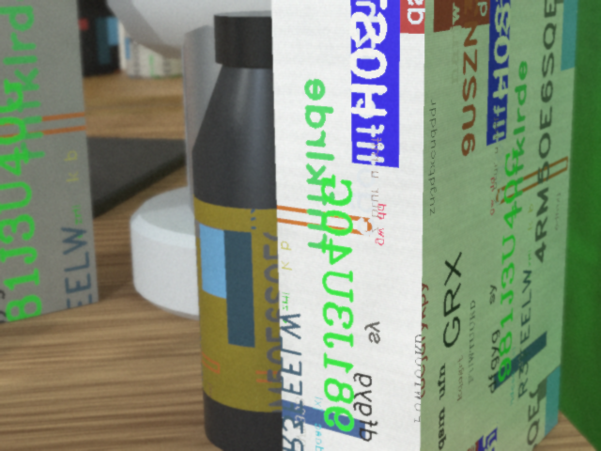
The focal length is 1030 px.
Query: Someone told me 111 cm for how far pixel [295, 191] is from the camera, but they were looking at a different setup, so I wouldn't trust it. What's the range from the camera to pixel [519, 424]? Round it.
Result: 28 cm
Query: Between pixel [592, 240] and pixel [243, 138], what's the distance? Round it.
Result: 60 cm
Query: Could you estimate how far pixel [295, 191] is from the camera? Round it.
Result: 23 cm
